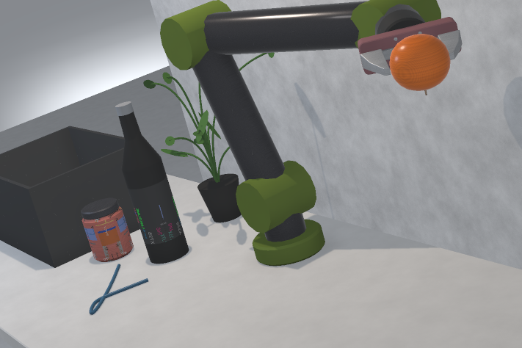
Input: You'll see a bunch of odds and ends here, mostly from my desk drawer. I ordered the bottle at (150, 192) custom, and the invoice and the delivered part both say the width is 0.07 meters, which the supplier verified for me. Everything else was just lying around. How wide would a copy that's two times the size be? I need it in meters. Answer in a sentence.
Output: Going by the figure you gave, it's 0.14 meters.
